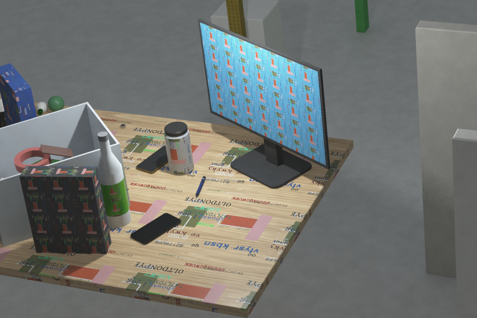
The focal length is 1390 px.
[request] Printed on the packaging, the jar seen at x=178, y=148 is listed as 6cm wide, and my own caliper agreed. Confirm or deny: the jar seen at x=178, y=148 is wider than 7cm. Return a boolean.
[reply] False
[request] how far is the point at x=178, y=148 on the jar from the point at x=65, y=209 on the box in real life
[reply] I get 39cm.
